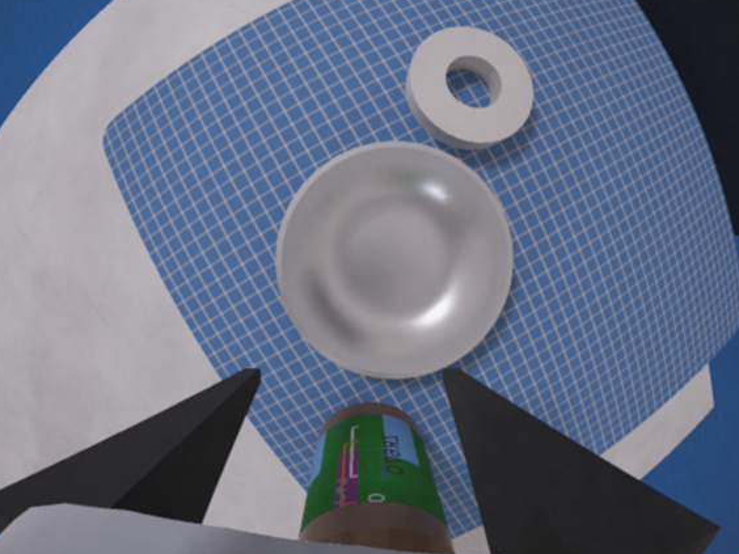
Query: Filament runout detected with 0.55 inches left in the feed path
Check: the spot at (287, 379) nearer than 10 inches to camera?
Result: yep
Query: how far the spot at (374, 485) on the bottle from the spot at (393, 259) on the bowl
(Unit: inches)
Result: 5
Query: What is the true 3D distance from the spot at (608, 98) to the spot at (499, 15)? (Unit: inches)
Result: 4
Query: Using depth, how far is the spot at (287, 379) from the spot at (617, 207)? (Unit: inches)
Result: 9
